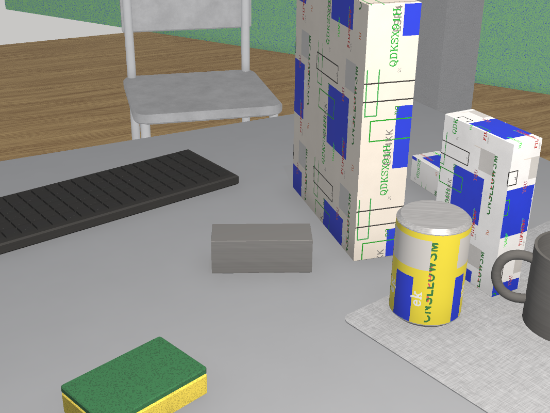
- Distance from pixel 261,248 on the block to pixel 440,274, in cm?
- Around 21 cm
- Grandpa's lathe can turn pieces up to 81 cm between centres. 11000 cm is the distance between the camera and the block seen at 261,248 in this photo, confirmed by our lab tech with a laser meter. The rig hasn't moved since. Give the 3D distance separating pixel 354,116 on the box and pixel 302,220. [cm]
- Around 19.9 cm
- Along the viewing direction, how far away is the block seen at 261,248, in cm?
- About 87.1 cm, going by the photo. Is 11000 cm a typo?
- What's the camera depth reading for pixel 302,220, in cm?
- Around 100.8 cm
